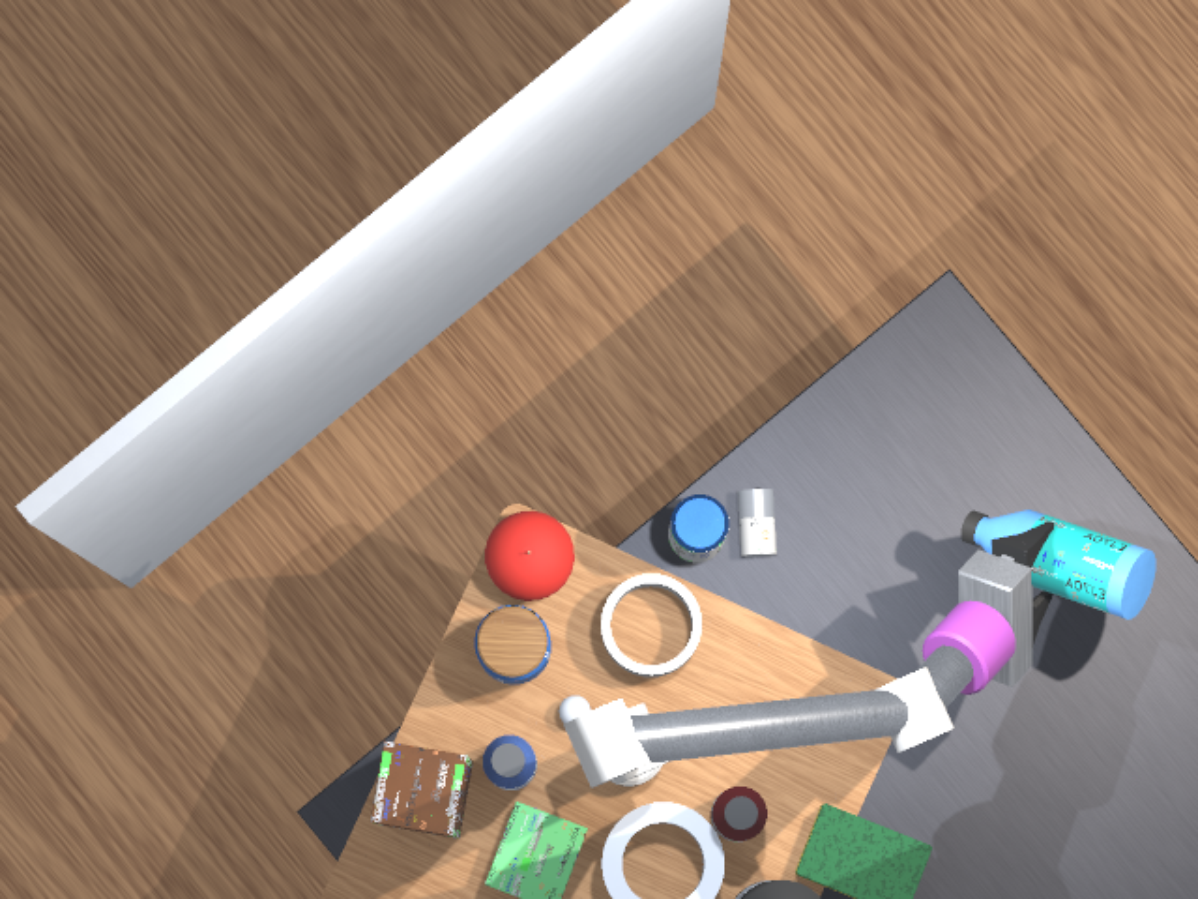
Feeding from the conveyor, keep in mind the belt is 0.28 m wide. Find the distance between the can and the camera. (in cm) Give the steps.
Actual span: about 5.3 cm
Edge pixels: (669, 528), (727, 528)
Span in the image = 727 - 669 = 58 px
Focal length: about 4420 px
Depth = focal length * actual span / span in the image = 4420 * 5.3 / 58 = 403.9 cm
